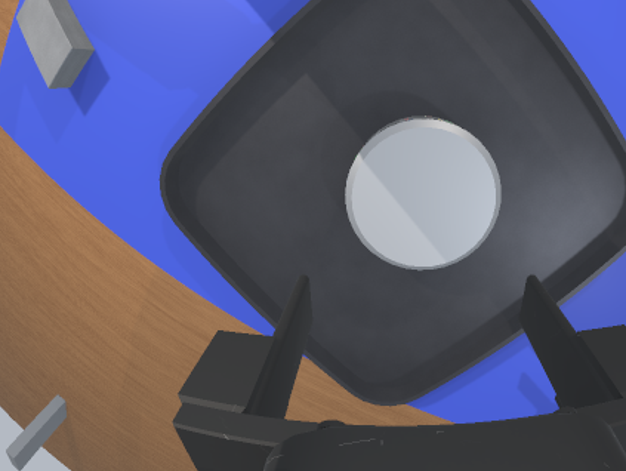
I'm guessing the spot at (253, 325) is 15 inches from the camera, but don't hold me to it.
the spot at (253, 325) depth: 11.5 inches.
